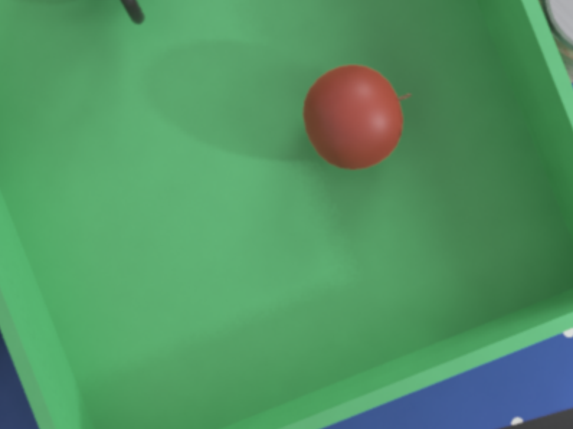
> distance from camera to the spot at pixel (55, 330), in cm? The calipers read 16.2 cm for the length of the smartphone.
88.6
